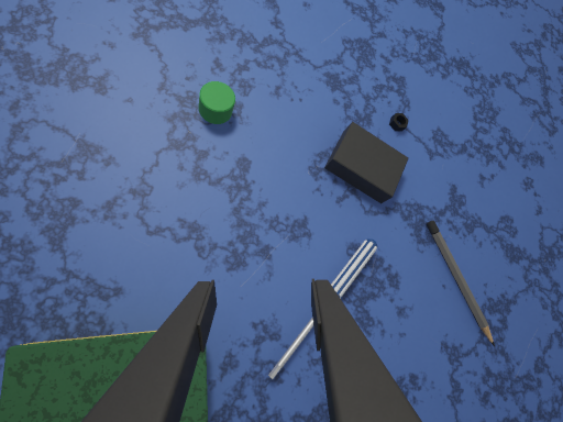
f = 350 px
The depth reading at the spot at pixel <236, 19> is 34.2 cm.
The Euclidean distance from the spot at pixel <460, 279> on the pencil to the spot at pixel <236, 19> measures 32.8 cm.
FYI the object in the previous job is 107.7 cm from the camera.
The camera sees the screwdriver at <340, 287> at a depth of 27.9 cm.
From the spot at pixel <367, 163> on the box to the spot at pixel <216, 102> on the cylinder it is 14.1 cm.
